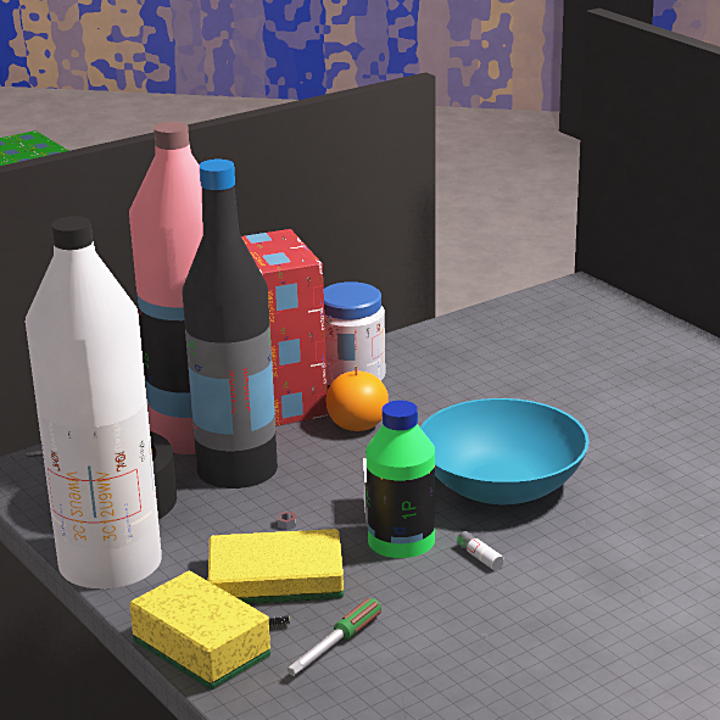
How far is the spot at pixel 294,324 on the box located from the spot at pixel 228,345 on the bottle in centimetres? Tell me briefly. Straight line: 14 centimeters.
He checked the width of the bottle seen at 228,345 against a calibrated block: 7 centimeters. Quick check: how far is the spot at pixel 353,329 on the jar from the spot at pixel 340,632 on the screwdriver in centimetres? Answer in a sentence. I get 42 centimeters.
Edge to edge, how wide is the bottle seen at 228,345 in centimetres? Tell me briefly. 7 centimeters
